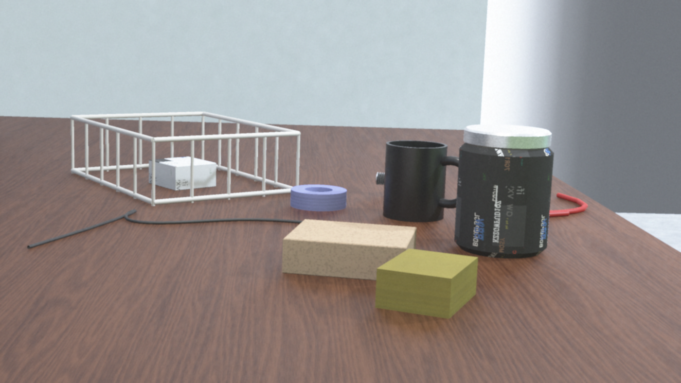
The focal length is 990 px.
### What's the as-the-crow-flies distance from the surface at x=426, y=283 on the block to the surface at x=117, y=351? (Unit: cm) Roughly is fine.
~23 centimetres

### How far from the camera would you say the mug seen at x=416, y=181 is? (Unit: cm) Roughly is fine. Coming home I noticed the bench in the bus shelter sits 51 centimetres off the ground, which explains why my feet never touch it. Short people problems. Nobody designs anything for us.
~105 centimetres

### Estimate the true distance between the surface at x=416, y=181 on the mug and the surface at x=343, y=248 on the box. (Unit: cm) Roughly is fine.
~25 centimetres

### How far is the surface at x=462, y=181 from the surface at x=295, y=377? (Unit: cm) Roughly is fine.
~38 centimetres

